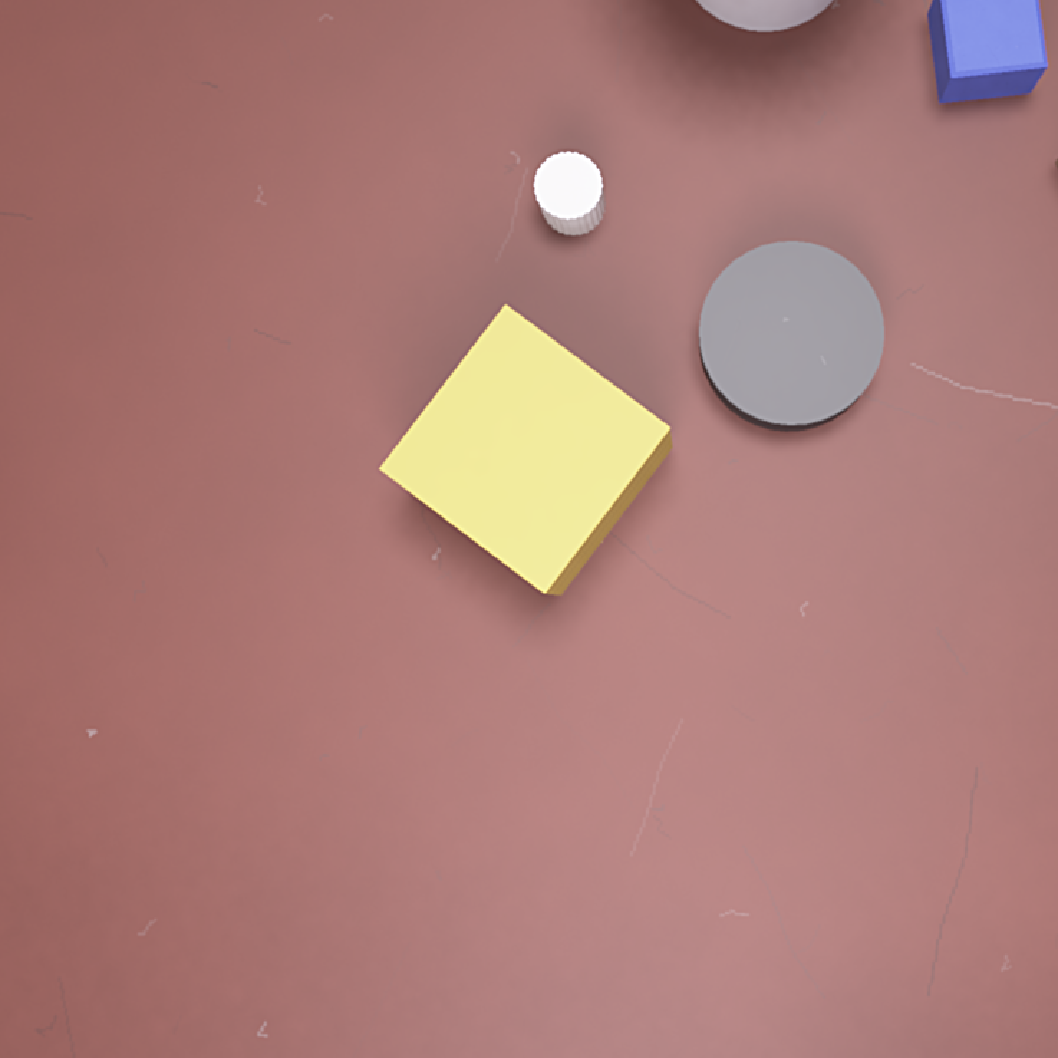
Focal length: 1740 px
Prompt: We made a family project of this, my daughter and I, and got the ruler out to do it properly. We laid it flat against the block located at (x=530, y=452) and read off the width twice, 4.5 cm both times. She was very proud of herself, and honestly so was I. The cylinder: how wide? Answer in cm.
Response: 4.1 cm.

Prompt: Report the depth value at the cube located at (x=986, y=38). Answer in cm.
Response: 38.6 cm.

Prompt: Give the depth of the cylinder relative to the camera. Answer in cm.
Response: 38.8 cm.

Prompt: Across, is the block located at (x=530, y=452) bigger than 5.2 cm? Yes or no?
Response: No.

